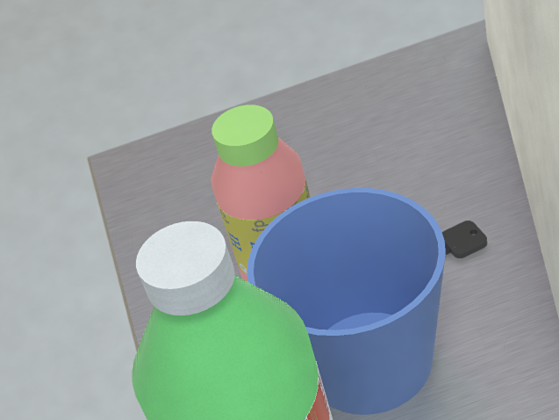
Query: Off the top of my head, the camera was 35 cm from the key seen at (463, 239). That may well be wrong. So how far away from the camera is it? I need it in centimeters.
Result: around 57.8 cm
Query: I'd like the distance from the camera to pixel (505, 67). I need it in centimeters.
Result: around 61 cm
